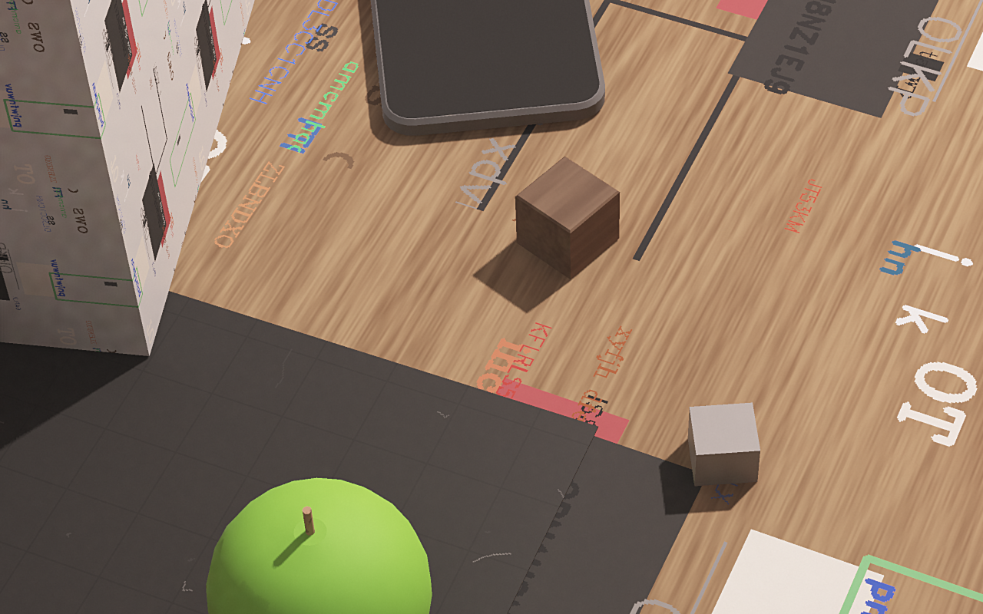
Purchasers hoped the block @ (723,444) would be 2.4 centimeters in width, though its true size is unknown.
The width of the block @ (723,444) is 2.1 centimeters.
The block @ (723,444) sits 72.7 centimeters from the camera.
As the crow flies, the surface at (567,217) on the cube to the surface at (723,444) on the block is 9.6 centimeters.
